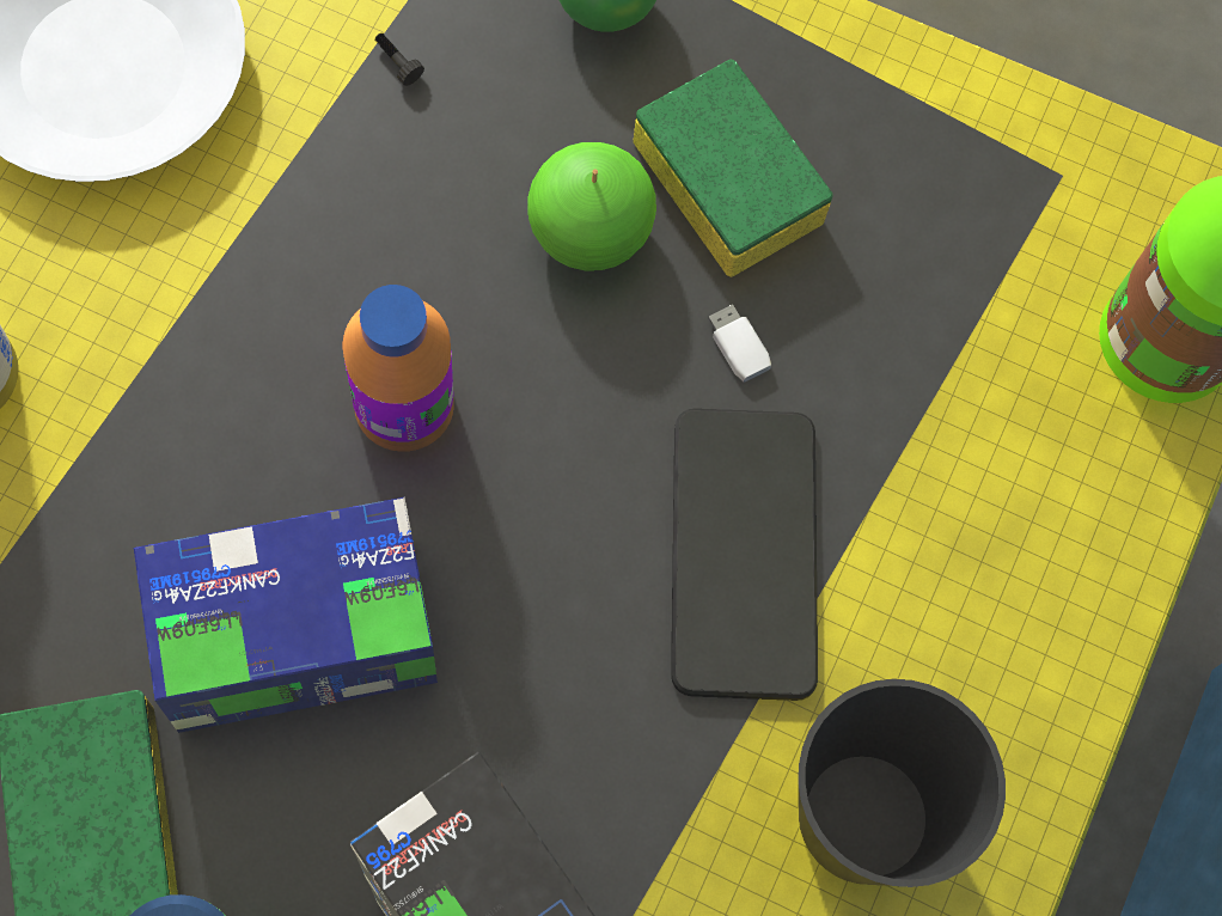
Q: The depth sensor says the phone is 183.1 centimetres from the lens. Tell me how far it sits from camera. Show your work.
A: Depth = 183.1 cm (given)
No estimate is needed, so the answer is 183.1 cm.
